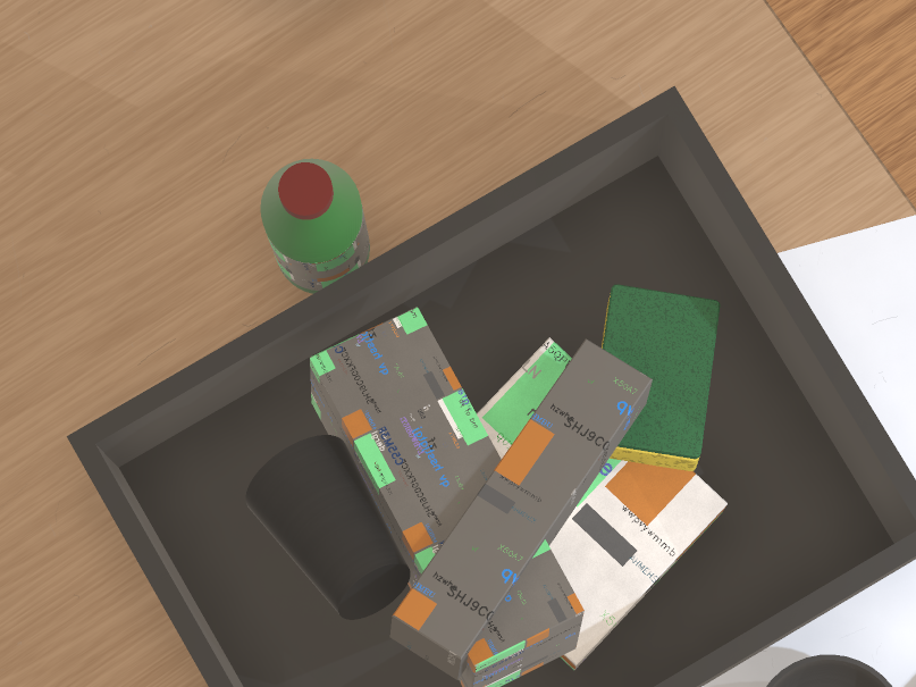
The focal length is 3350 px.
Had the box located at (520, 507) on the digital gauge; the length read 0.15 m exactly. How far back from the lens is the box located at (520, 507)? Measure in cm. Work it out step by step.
True size = 15.0 cm, as given
Opposite edges: (419, 655), (621, 360)
Size in the image = √((621 - 419)² + (655 - 360)²) = 358 px
Distance from the camera = focal length × true size / size in the image = 3350 × 15.0 / 358 = 140.4 cm
